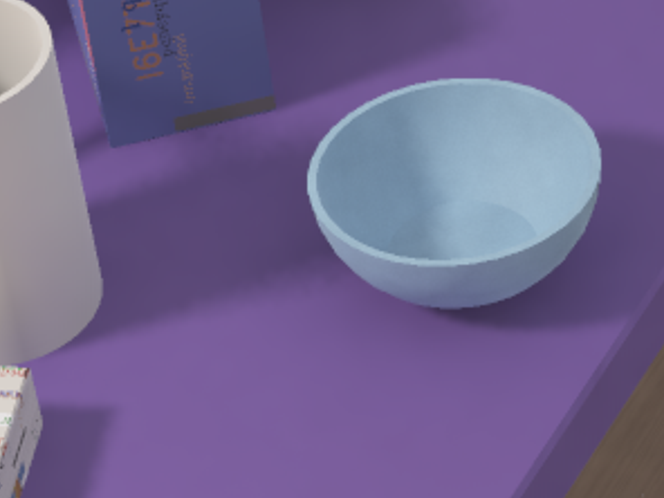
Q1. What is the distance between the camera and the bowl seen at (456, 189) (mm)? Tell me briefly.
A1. Roughly 1169 mm.

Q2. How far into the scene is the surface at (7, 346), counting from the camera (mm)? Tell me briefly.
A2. Around 1131 mm.

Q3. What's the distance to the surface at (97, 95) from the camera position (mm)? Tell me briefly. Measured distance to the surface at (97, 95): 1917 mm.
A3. The depth is 1917 mm.

